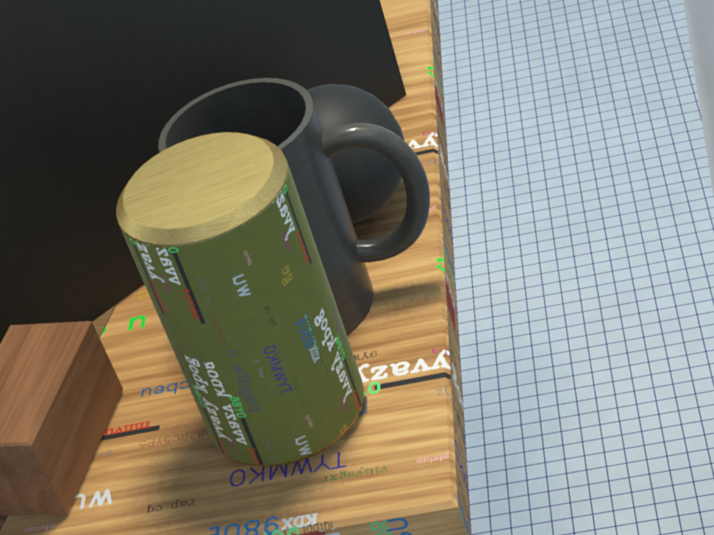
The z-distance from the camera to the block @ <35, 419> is 66 centimeters.
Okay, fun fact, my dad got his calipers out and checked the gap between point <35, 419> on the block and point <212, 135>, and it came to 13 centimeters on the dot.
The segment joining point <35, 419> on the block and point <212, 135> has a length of 13 centimeters.
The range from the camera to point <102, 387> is 69 centimeters.
